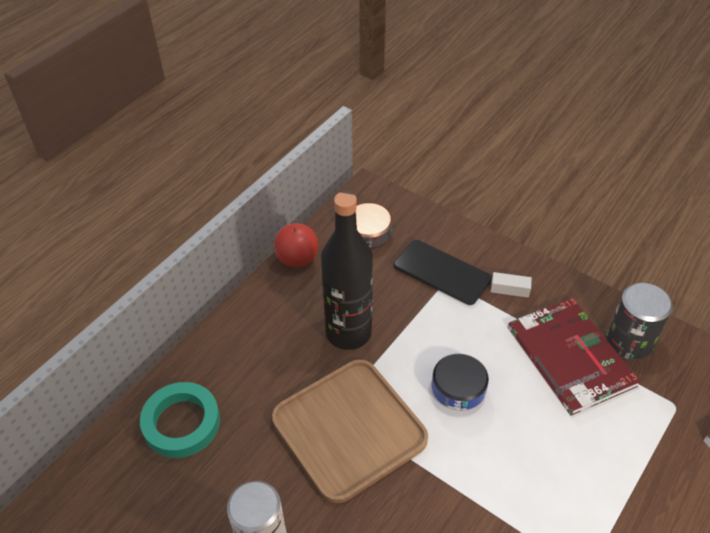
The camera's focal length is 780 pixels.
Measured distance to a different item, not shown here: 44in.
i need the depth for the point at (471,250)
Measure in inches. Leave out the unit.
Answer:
54.9
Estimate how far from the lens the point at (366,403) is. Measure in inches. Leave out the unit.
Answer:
46.7
